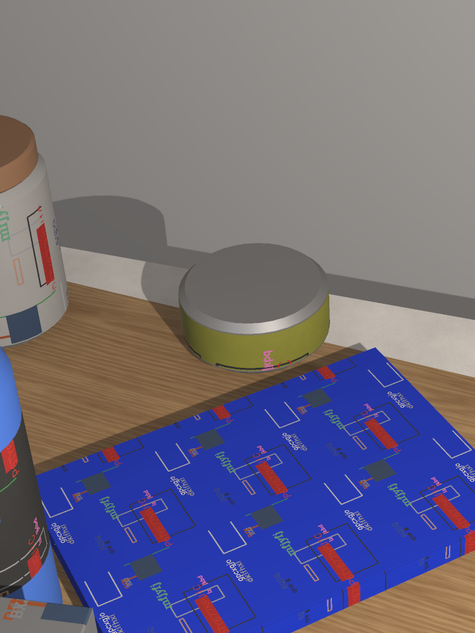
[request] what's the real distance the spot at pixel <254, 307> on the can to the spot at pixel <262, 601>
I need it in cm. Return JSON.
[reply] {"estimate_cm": 18.8}
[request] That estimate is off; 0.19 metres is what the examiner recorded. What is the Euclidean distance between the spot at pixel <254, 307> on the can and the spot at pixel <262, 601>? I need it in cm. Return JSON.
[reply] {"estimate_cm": 19}
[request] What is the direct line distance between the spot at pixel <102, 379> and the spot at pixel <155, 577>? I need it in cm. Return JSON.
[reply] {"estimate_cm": 16.4}
